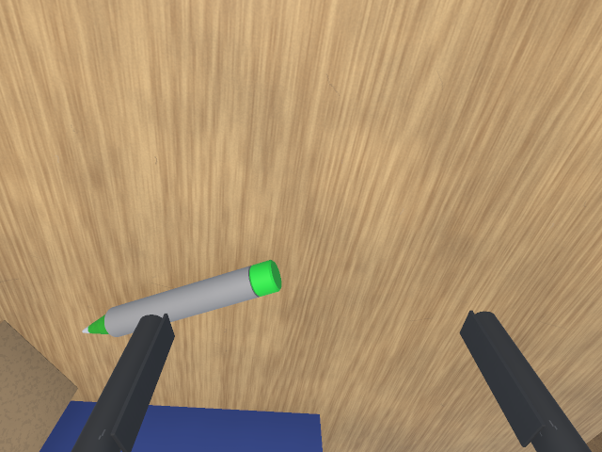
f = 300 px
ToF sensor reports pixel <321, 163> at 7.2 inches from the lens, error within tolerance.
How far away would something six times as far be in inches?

Going by the figure you gave, it's 43.2 inches.

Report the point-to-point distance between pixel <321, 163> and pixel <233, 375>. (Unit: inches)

Straight line: 8.7 inches.

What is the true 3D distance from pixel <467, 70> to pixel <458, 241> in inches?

It comes to 4.4 inches.

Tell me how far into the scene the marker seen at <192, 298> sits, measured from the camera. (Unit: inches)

It's 8.2 inches away.

